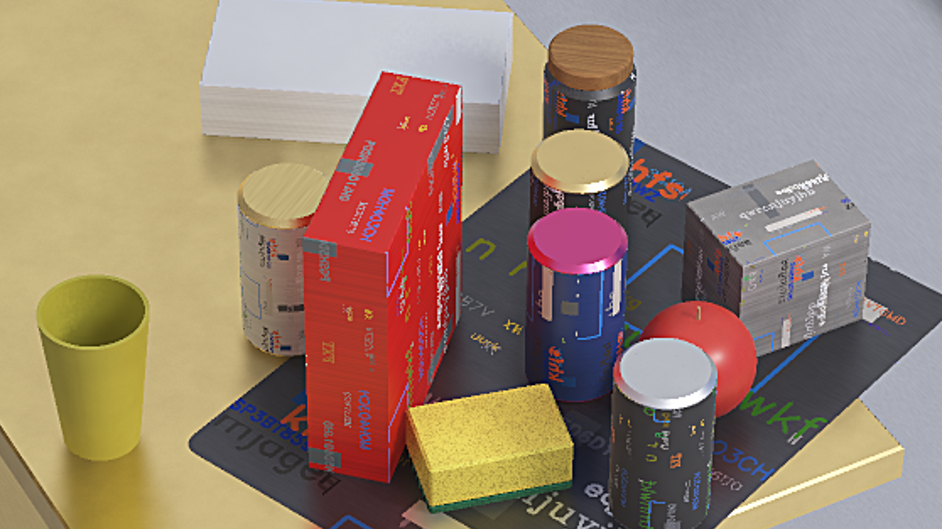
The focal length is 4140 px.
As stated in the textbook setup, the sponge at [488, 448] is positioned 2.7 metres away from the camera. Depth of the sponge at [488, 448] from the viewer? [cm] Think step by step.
Distance ~ 270.0 cm (from the question)
No estimate is needed, so the answer is 270.0 cm.
